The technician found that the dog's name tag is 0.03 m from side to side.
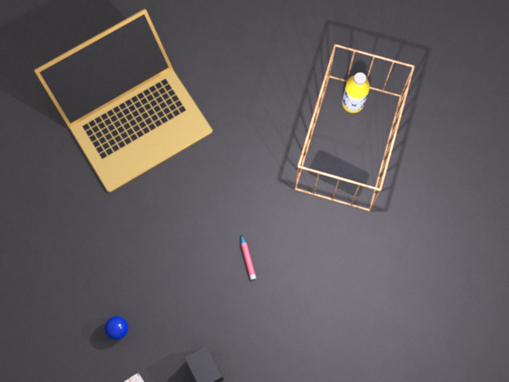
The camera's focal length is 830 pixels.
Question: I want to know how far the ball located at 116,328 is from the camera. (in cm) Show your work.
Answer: Actual size ≈ 5.7 cm
Opposite edges: (104, 328), (128, 328)
Size in pixels = 128 - 104 = 24 px
Depth = focal length * actual size / size in pixels = 830 * 5.7 / 24 = 197.1 cm
